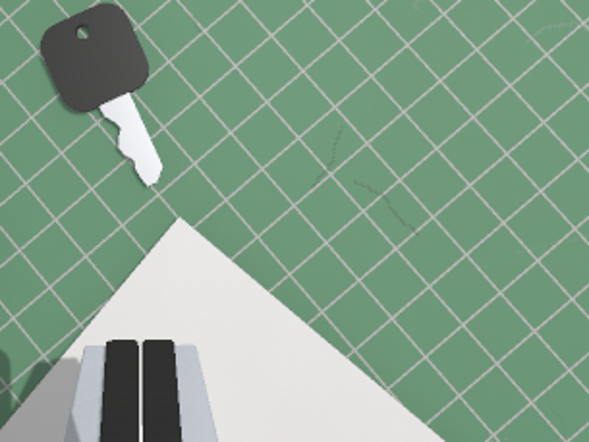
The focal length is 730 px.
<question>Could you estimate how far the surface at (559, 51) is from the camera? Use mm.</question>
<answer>206 millimeters.</answer>
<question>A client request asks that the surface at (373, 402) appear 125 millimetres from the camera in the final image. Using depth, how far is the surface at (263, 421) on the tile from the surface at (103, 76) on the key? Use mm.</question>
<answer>97 millimeters.</answer>
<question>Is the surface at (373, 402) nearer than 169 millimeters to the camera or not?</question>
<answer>Nope.</answer>
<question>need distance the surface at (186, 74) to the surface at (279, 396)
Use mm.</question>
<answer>86 millimeters.</answer>
